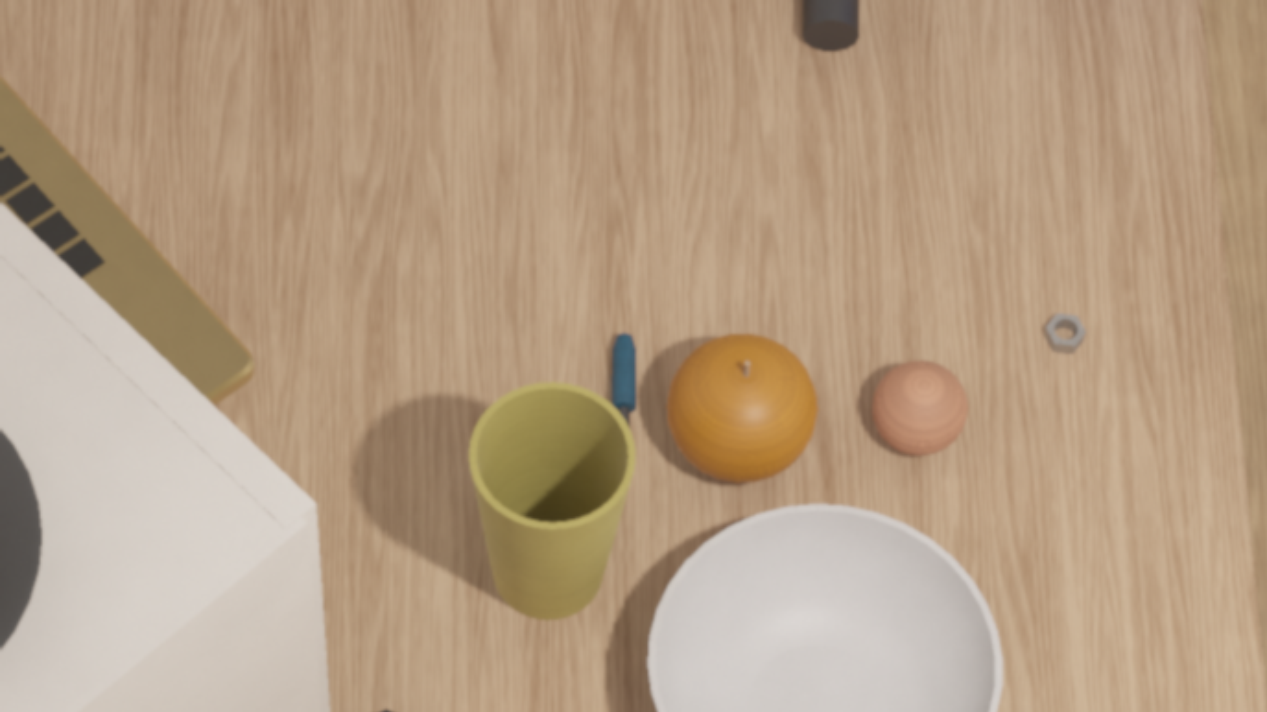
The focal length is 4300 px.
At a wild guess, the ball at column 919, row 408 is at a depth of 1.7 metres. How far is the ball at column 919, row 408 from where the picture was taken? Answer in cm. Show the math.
True size ≈ 4.1 cm
Opposite edges: (887, 440), (952, 375)
Size in the image = √((952 - 887)² + (440 - 375)²) = 92 px
Depth = focal length · true size / size in the image = 4300 · 4.1 / 92 = 191.6 cm
